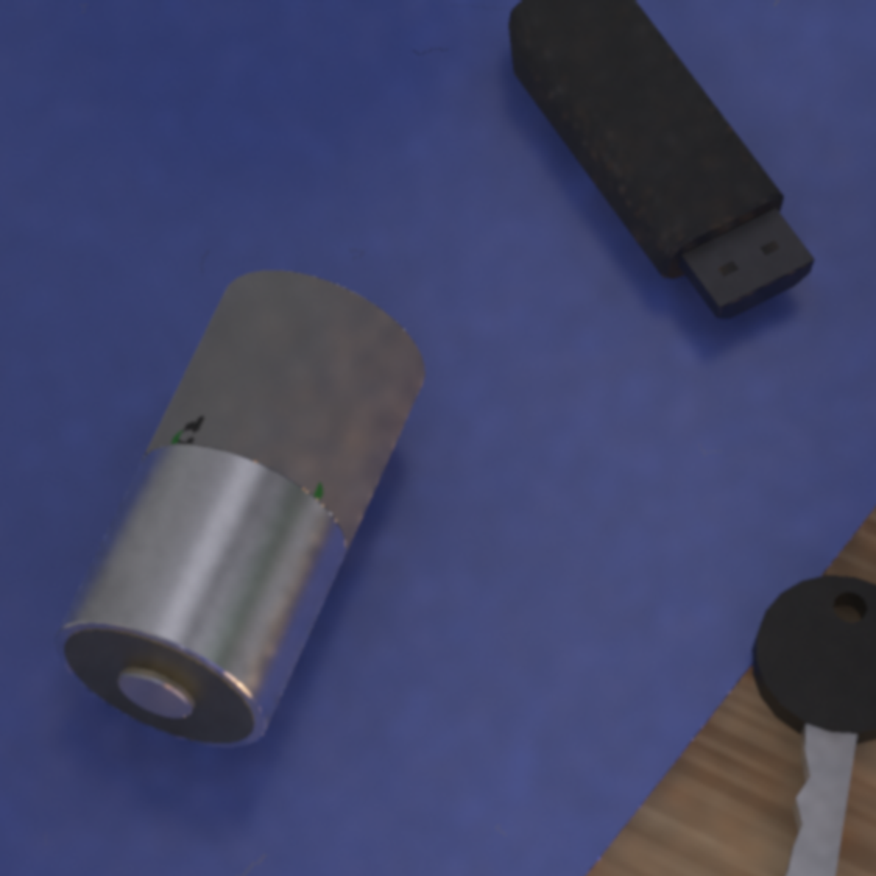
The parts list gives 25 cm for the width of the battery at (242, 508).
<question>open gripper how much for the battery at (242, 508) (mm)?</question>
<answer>About 25mm, going by the photo. Is 25 cm a typo?</answer>
